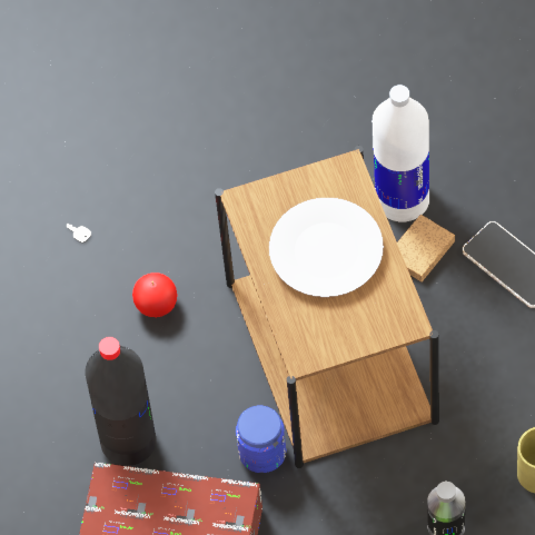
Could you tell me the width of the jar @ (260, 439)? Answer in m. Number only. 0.07
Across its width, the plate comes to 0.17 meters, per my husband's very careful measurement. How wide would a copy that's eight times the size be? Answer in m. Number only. 1.36
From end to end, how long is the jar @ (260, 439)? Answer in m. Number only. 0.11
